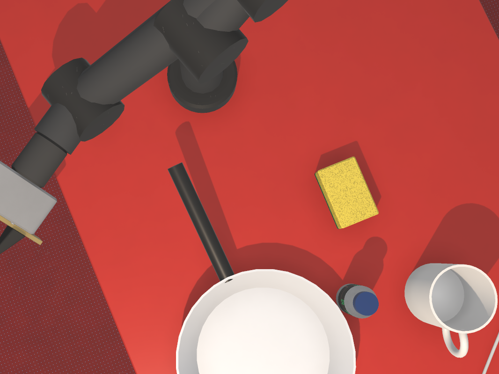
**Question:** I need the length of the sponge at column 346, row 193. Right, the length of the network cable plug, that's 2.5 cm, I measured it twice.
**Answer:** Approximately 8.6 cm

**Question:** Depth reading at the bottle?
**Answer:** Approximately 78.4 cm

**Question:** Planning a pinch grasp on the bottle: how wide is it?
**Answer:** Approximately 4.1 cm

